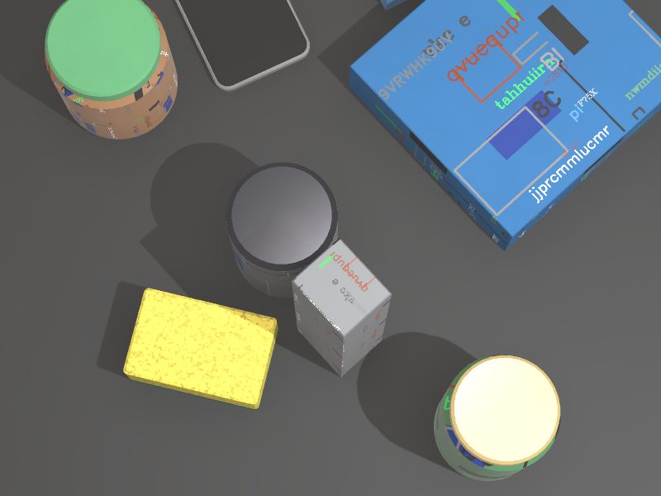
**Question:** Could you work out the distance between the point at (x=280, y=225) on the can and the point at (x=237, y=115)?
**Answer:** 0.158 m

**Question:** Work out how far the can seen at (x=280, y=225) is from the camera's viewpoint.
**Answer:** 1.058 m

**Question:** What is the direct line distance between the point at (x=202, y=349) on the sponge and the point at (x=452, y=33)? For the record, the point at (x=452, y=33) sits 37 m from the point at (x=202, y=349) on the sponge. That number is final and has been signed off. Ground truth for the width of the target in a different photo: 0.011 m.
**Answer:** That 37 m doesn't fit this picture. I'd estimate 0.285 m.

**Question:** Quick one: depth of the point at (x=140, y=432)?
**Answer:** 1.14 m

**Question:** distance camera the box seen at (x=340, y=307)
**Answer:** 0.962 m

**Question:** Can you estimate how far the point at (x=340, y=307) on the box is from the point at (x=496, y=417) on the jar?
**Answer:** 0.132 m

